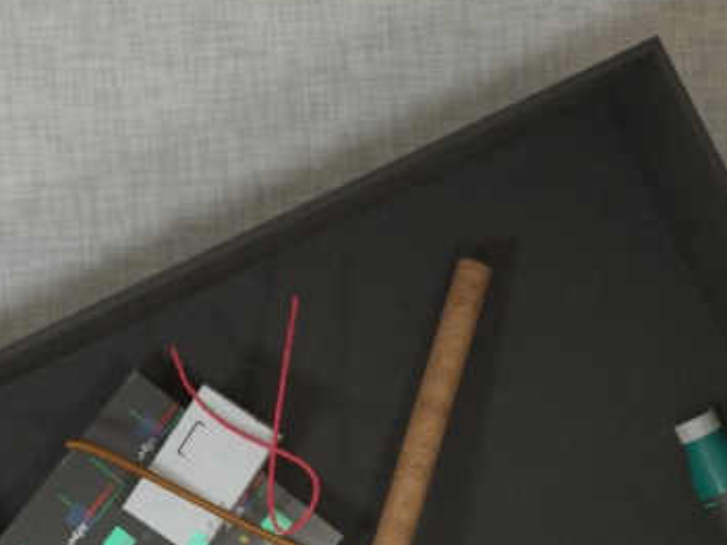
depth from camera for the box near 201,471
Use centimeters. The depth is 148cm.
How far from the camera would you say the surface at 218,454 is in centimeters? It's about 148cm away.
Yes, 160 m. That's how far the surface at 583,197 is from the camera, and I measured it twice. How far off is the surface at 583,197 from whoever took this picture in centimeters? That 160 m doesn't fit this picture. I'd estimate 160cm.
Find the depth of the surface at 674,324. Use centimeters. It's about 159cm away.
